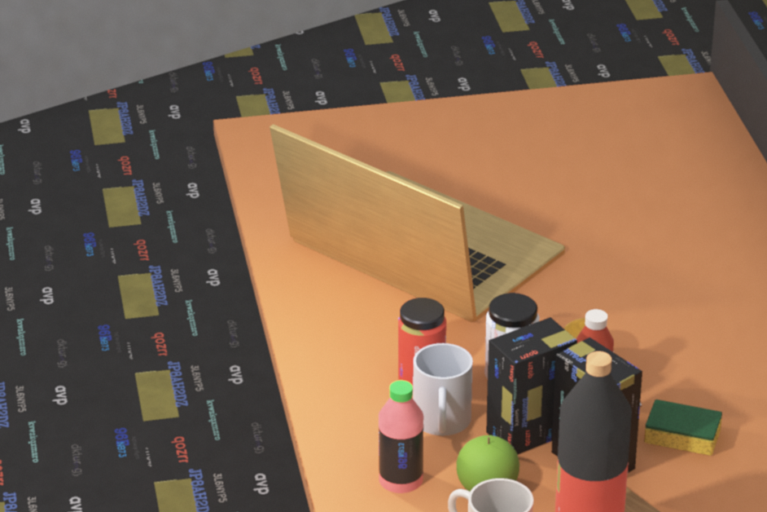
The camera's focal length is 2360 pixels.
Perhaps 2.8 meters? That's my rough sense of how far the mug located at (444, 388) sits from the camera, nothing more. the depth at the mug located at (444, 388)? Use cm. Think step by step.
Physical span ≈ 7.8 cm
Opposite edges: (414, 389), (471, 389)
Apparent span = 471 − 414 = 57 px
Distance = focal length × physical span / apparent span = 2360 × 7.8 / 57 = 322.9 cm
